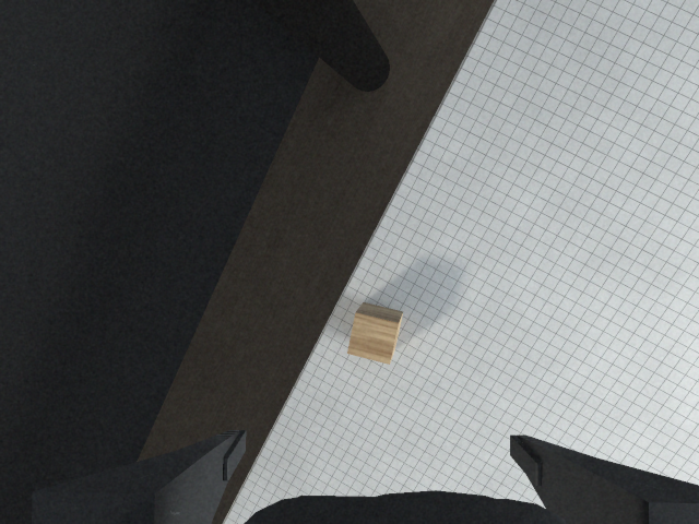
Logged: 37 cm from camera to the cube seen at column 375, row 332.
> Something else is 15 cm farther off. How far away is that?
52 cm
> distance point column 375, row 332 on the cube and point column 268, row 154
79.9 cm
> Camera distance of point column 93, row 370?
85.7 cm
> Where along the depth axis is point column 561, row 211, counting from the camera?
36.2 cm
